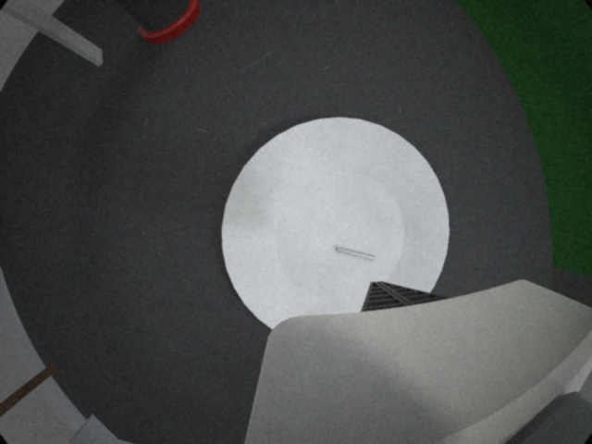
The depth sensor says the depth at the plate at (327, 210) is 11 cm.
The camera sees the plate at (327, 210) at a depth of 11 cm.
